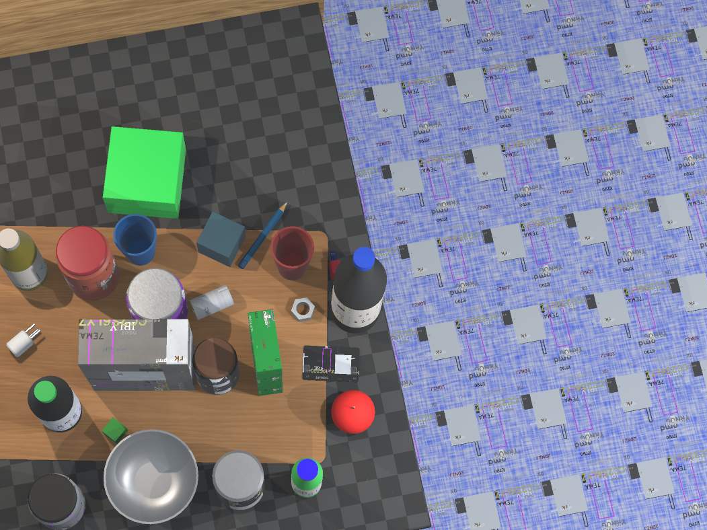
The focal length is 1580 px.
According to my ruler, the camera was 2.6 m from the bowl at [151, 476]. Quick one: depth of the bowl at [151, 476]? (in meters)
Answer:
2.6 m
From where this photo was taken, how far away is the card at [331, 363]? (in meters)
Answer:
2.67 m
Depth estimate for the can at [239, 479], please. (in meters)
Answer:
2.49 m
